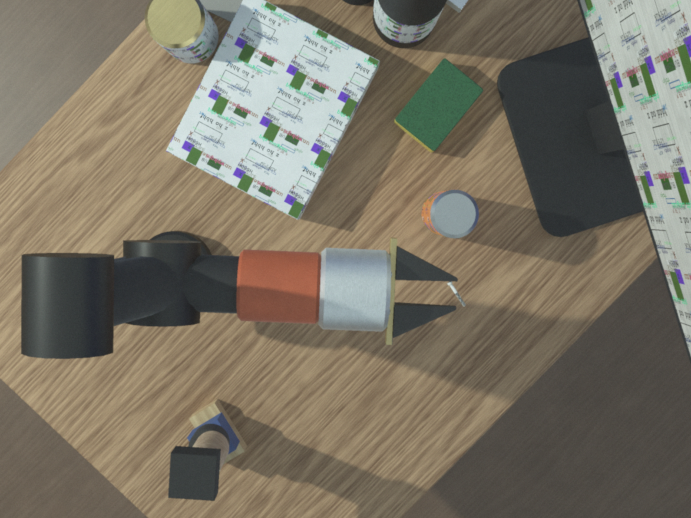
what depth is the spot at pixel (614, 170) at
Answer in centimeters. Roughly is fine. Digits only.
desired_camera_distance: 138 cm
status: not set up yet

120

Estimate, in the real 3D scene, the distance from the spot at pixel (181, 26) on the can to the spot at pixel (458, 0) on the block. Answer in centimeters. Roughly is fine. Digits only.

33

